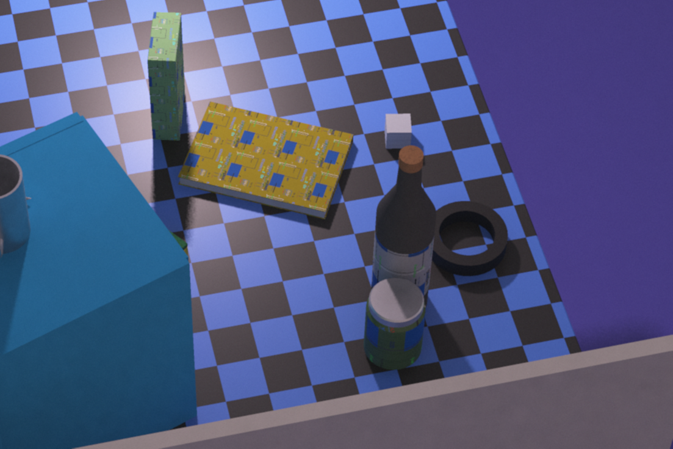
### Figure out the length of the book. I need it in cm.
21 centimetres, roughly.

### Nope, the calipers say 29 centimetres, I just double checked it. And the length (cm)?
29 centimetres.

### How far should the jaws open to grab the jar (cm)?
10 centimetres

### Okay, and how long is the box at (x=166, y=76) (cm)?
25 centimetres end to end.

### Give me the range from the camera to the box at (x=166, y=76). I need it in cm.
The camera is 378 centimetres from the box at (x=166, y=76).

